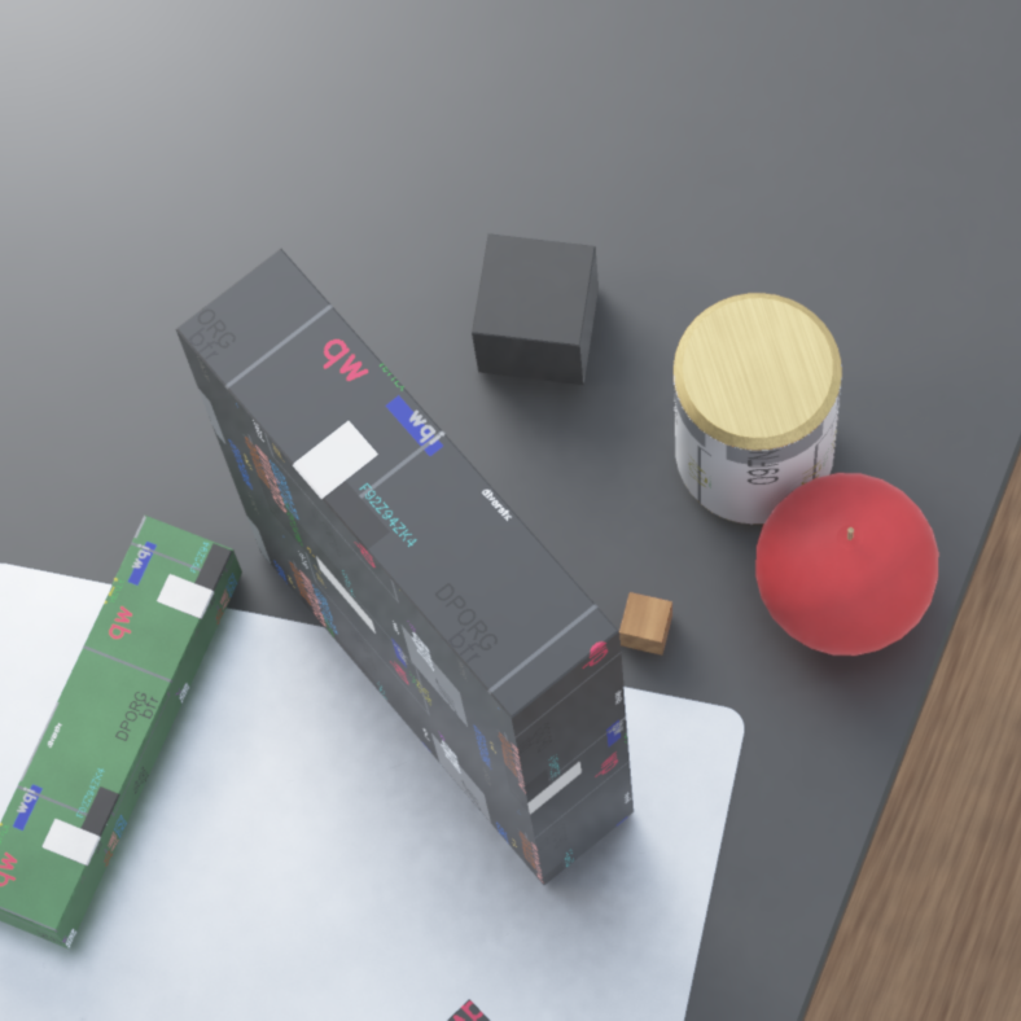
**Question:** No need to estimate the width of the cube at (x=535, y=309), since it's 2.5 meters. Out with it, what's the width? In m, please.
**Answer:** Roughly 0.05 meters. The 2.5 meters figure must have the wrong number or unit.

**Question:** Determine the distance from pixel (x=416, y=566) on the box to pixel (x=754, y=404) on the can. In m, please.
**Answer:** ~0.25 meters

